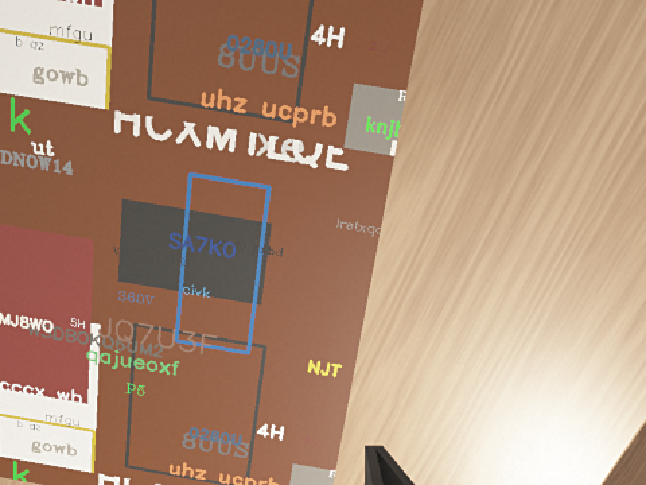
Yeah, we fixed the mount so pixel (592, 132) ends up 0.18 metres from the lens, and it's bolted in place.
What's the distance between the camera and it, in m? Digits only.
0.18
